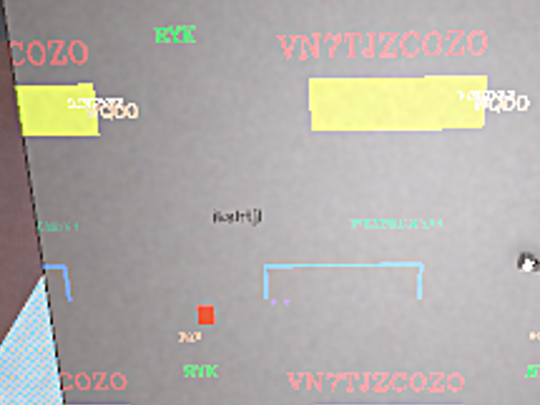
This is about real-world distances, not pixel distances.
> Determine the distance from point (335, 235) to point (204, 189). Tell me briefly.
Estimated: 74 millimetres.
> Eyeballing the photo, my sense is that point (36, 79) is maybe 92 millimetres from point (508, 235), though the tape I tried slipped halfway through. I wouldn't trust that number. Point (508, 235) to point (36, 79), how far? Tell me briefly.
Roughly 260 millimetres.
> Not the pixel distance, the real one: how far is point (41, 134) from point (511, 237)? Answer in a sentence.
They're about 255 millimetres apart.
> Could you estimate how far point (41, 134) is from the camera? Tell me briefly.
Estimated at 459 millimetres.
